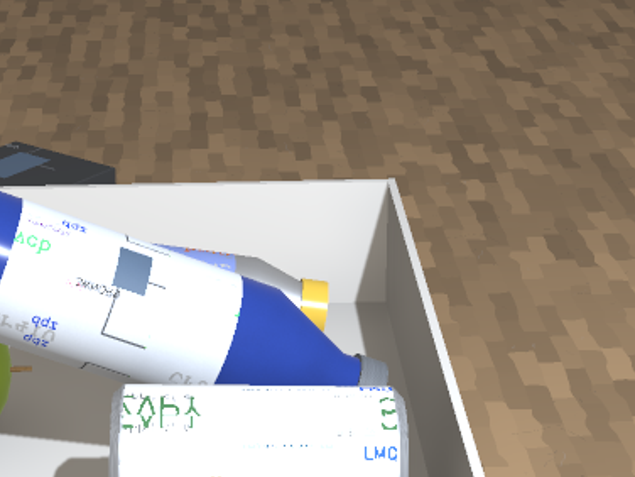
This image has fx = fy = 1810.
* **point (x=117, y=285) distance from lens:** 77 cm
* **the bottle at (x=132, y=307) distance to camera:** 77 cm
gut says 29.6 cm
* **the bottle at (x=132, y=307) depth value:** 77 cm
